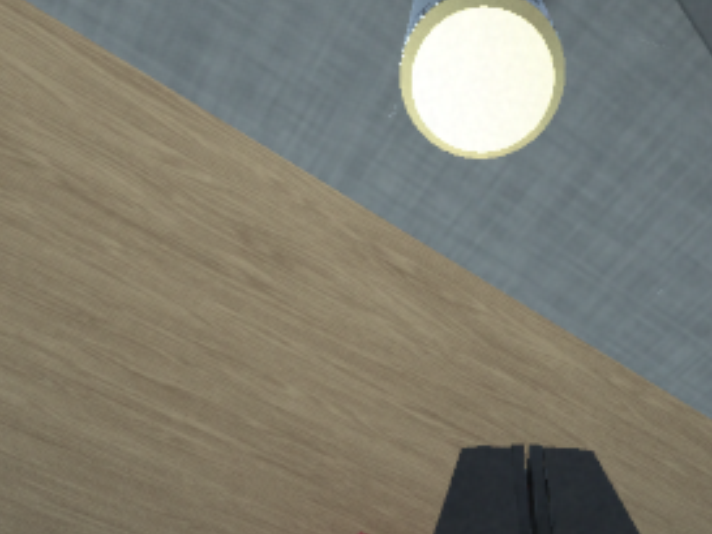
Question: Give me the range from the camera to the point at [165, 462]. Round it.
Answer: 179 centimeters

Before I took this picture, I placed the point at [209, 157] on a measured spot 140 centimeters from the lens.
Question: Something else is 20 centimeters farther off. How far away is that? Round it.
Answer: 160 centimeters

